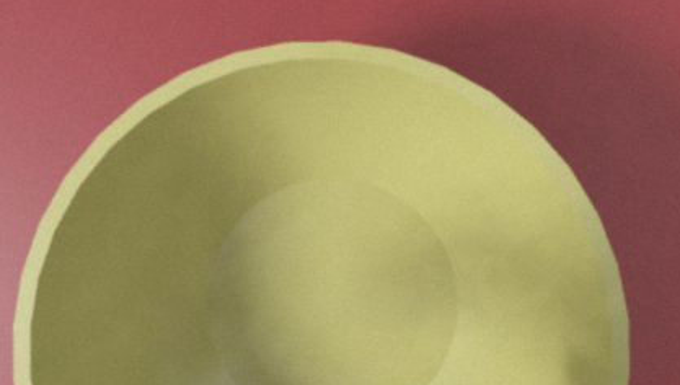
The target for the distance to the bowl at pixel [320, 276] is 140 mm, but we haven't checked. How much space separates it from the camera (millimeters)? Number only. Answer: 164
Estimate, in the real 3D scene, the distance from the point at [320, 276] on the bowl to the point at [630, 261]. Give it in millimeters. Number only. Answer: 73
